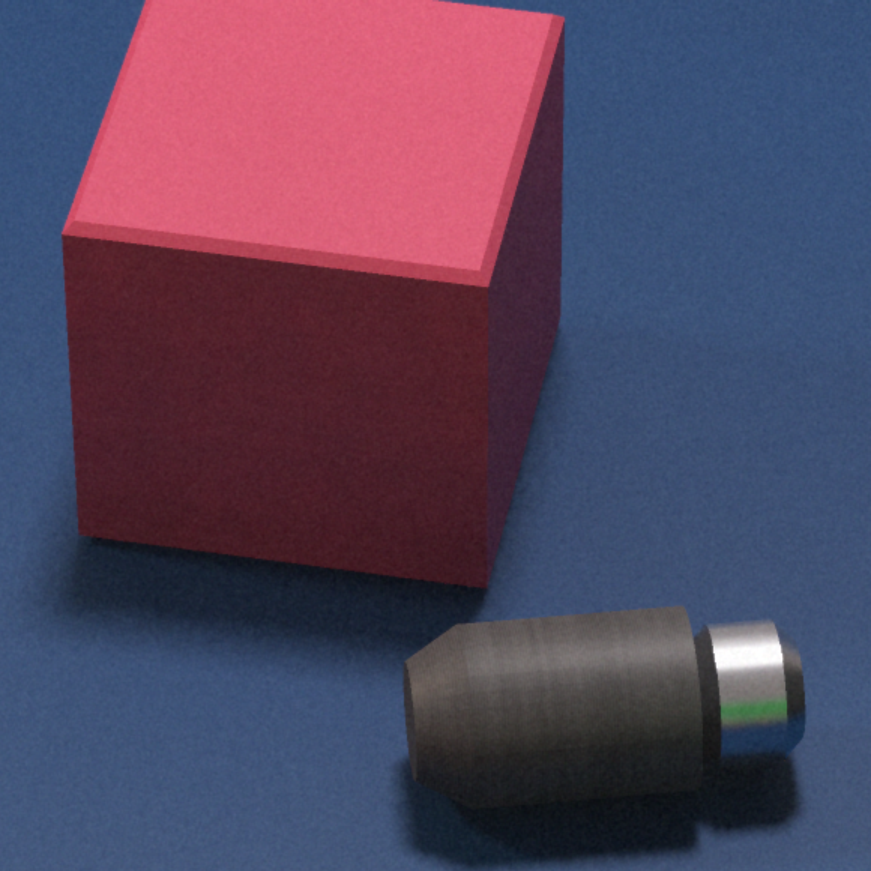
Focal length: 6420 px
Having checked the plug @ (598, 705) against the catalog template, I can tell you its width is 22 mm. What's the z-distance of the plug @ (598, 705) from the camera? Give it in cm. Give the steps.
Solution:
Real span ≈ 2.2 cm (your figure)
Edges: (597, 614), (612, 796)
Apparent span = √((612 − 597)² + (796 − 614)²) = 183 px
Depth = focal length × real span / apparent span = 6420 × 2.2 / 183 = 77.2 cm
